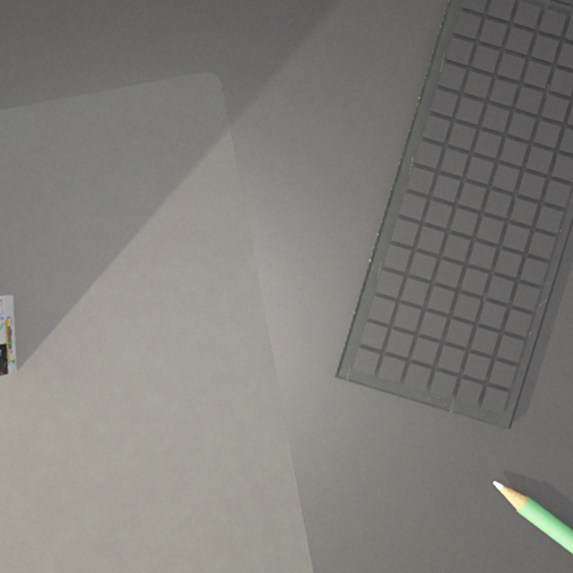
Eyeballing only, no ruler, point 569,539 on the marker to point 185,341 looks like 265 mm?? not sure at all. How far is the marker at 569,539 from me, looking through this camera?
The marker at 569,539 sits about 808 mm away.
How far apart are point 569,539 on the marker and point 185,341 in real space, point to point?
About 308 mm, straight-line.
